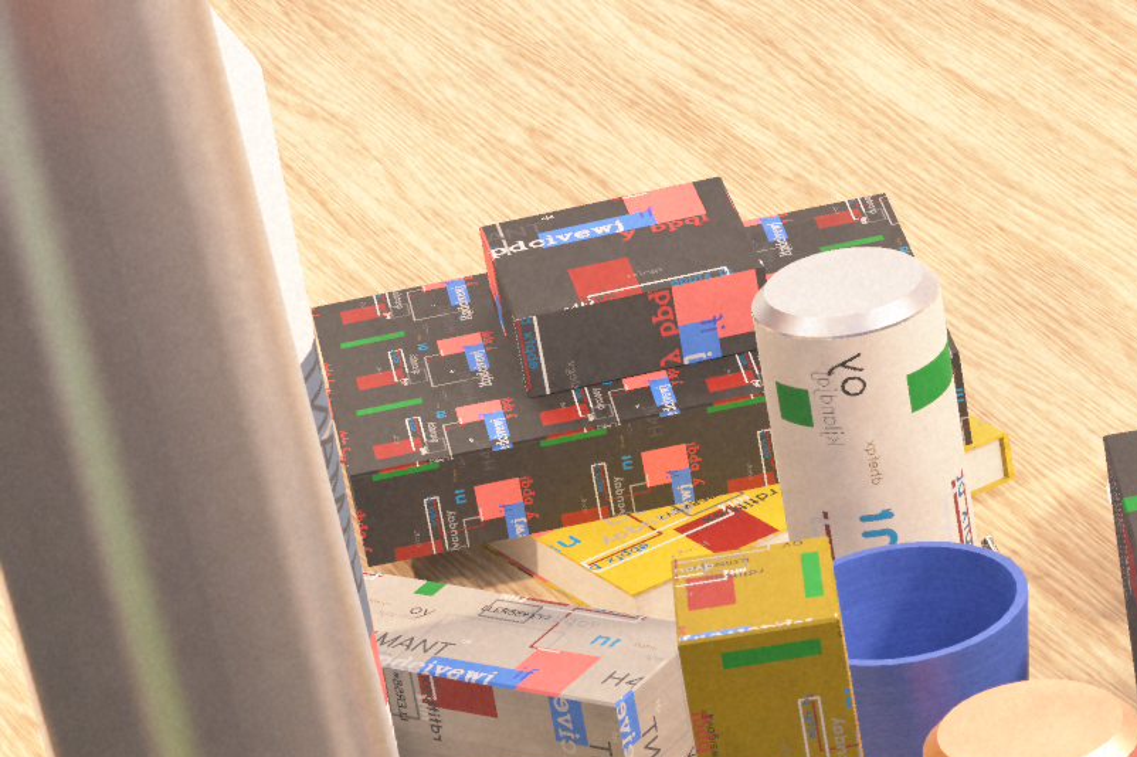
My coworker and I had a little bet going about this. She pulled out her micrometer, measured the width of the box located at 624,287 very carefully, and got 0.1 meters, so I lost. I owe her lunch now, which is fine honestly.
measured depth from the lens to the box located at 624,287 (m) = 2.23
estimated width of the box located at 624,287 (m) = 0.1
